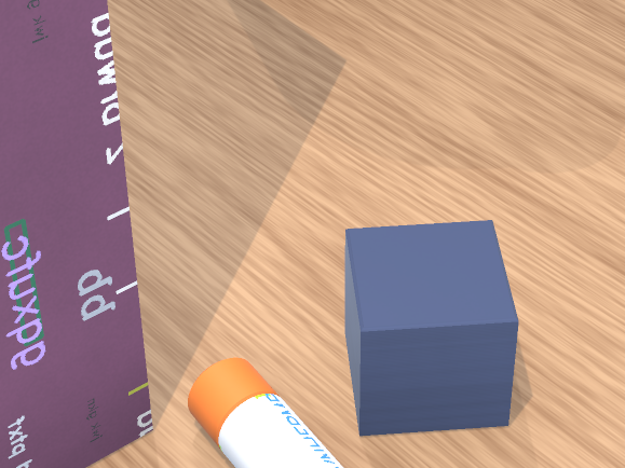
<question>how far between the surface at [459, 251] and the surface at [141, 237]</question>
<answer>94 mm.</answer>
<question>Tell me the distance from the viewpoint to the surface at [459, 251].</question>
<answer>362 mm.</answer>
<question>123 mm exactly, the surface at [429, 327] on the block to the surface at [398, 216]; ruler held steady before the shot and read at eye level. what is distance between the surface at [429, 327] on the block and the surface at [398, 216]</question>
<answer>123 mm.</answer>
